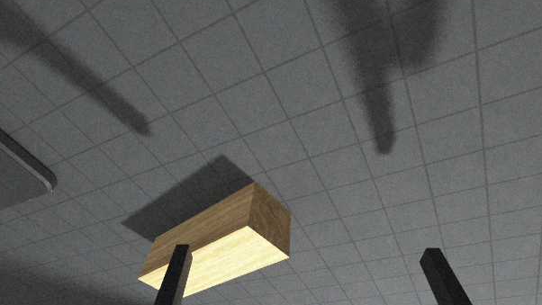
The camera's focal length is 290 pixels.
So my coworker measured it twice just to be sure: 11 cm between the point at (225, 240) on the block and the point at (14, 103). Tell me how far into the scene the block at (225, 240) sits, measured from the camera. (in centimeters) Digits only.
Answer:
13.1
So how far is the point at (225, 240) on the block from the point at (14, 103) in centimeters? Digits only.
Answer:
11
